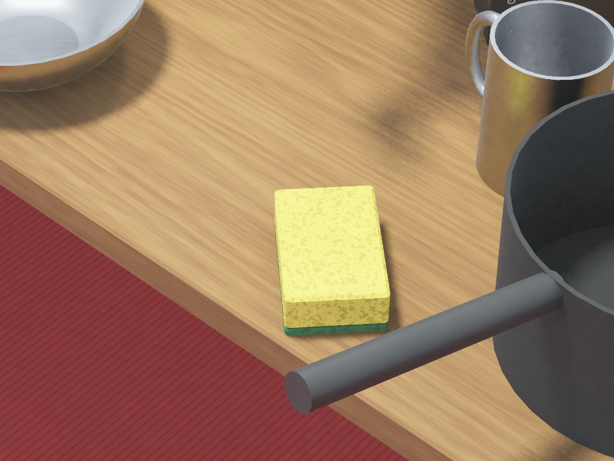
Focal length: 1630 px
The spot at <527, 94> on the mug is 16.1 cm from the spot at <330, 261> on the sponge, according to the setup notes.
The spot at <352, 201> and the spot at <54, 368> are 84.3 cm apart.
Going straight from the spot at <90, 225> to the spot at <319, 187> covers 15.2 cm.
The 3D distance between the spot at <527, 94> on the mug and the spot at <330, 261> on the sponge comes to 16.1 cm.
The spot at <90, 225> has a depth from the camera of 106.1 cm.
